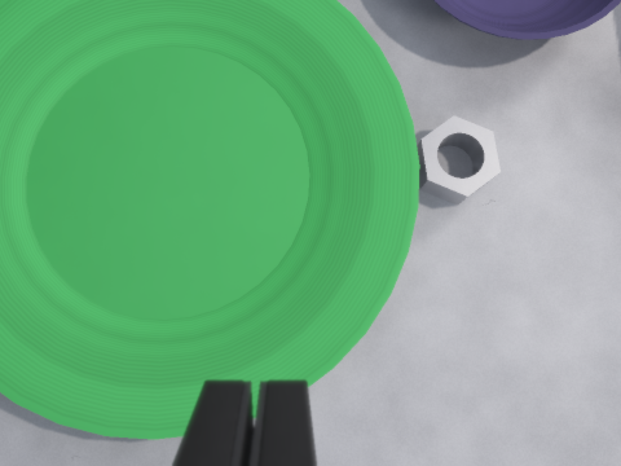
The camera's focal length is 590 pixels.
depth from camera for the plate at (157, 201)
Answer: 262 millimeters.
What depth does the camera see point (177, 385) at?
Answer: 239 millimeters.
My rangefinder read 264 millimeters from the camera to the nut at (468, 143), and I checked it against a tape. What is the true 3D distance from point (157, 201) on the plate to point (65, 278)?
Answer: 52 millimeters.
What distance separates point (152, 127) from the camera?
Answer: 268 millimeters.
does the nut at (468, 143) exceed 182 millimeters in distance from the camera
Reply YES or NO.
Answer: YES.
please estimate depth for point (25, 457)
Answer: 244 millimeters.
